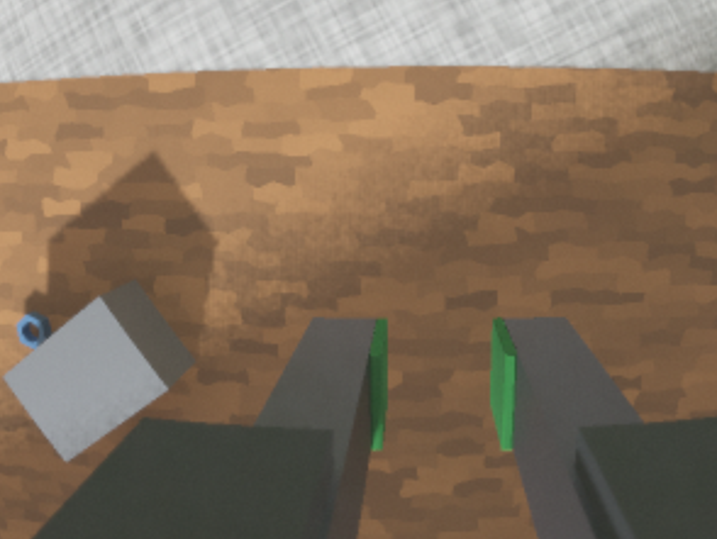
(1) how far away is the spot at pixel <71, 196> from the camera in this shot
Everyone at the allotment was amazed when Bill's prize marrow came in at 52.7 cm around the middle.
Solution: Around 38.6 cm.
